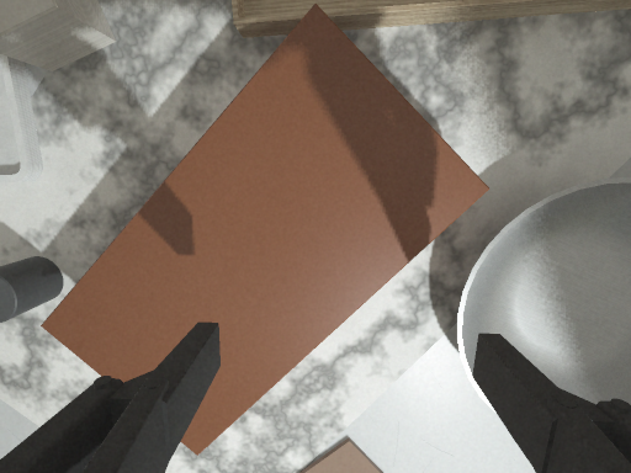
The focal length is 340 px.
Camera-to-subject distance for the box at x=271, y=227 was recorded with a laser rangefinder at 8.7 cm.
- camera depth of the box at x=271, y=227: 8.7 cm
